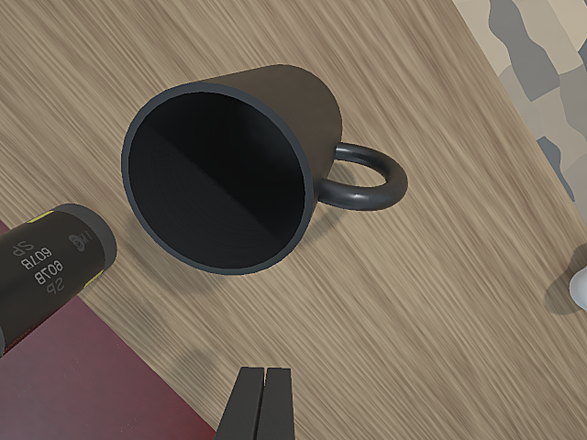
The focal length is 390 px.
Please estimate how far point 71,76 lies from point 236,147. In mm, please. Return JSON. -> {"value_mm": 120}
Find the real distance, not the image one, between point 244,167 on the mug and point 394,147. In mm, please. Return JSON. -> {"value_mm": 95}
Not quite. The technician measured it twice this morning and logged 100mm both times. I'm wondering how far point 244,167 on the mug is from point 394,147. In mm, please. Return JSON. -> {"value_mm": 100}
